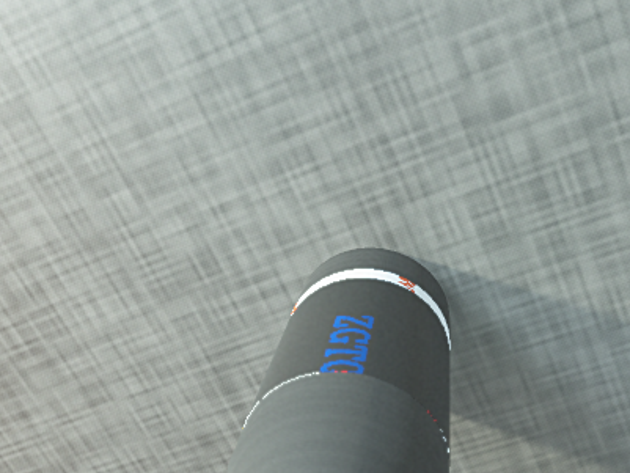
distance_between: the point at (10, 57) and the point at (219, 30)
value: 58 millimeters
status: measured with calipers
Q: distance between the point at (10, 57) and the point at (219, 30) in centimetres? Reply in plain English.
5.8 centimetres, as you mentioned.
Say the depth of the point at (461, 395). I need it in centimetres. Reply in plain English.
It's 22 centimetres away.
